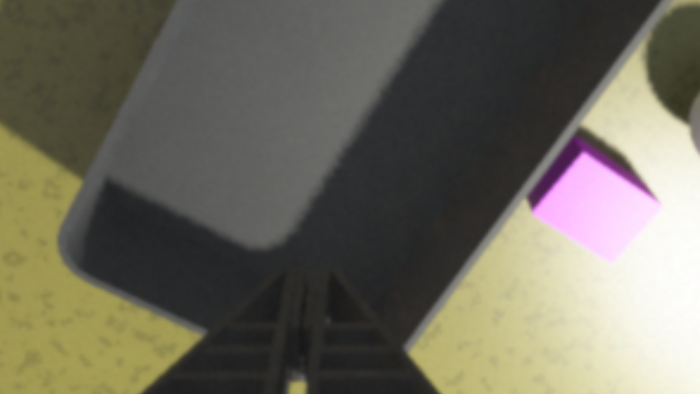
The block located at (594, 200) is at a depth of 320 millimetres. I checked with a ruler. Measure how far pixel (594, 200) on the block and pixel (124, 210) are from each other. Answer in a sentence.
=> It comes to 190 millimetres.
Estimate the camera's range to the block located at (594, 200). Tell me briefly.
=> From what you told me, 320 millimetres.
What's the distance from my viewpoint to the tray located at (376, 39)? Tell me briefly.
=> 309 millimetres from the camera.
